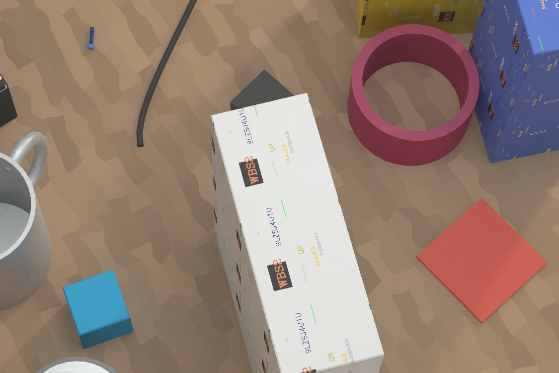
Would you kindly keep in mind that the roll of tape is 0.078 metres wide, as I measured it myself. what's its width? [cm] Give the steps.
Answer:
Physical size ≈ 7.8 cm (from the question)
There's nothing to calculate: the width is 7.8 cm.
